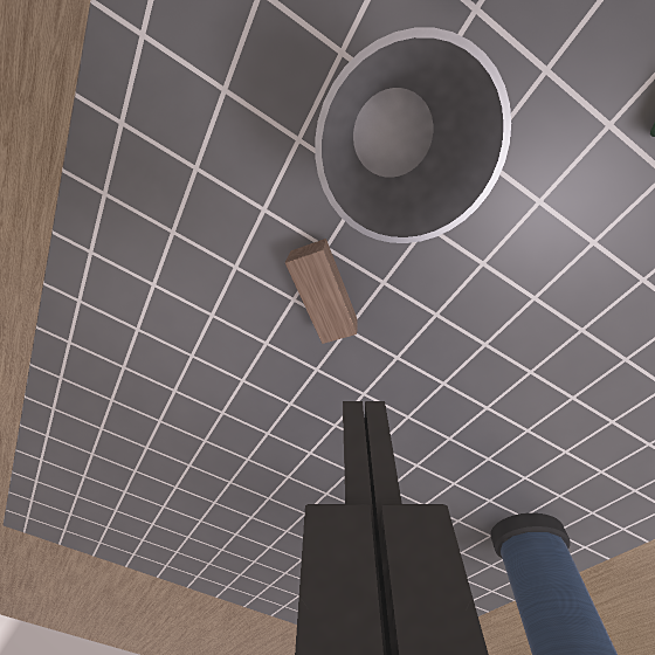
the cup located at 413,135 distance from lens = 238 millimetres
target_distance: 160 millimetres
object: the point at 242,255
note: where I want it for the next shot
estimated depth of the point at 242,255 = 297 millimetres
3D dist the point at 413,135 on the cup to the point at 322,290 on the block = 123 millimetres
